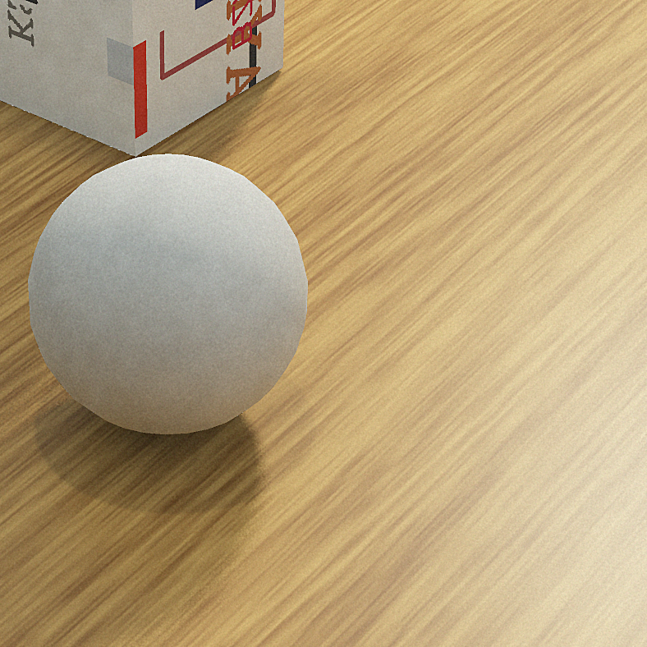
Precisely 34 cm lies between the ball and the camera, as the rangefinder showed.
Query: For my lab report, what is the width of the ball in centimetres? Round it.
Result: 4 cm.
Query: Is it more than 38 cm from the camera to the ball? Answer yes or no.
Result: No.
